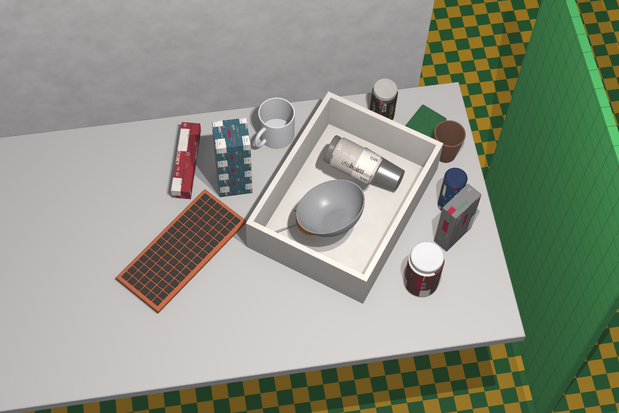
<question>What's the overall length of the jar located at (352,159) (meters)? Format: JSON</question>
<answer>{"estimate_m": 0.13}</answer>
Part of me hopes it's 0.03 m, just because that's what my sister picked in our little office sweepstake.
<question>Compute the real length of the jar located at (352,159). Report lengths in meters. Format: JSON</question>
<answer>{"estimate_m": 0.13}</answer>
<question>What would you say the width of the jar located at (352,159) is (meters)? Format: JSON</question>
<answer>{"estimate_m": 0.07}</answer>
